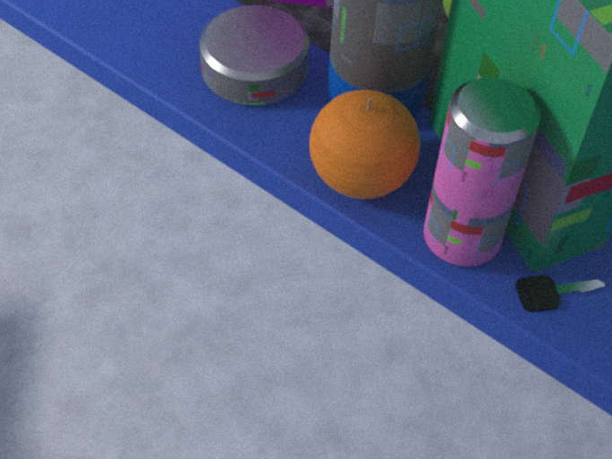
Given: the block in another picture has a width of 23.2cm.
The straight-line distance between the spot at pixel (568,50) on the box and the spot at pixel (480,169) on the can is 8.6cm.
